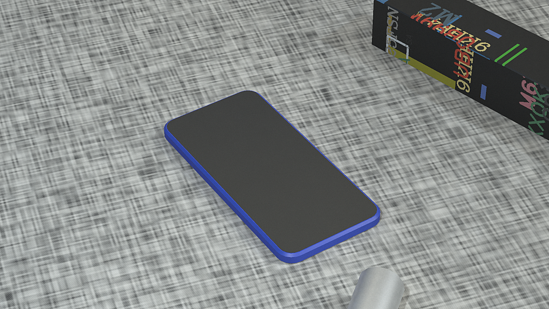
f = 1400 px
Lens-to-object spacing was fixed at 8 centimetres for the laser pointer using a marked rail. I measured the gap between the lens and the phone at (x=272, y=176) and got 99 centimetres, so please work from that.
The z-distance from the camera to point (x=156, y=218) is 97 centimetres.
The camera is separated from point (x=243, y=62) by 111 centimetres.
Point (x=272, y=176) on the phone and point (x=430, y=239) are 12 centimetres apart.
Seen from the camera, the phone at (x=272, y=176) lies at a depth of 99 centimetres.
